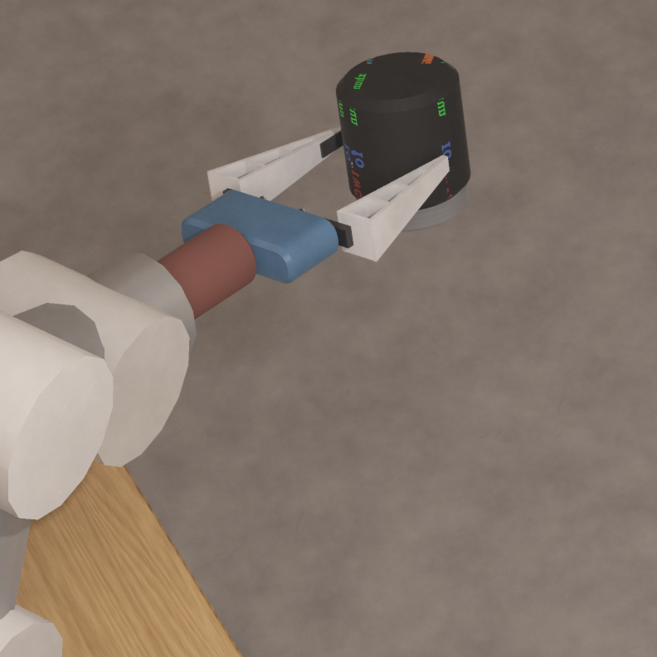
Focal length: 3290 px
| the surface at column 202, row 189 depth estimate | 3.44 metres |
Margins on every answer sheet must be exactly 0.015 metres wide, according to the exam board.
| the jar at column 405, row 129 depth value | 2.12 metres |
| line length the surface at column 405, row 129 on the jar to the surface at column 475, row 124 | 1.37 metres |
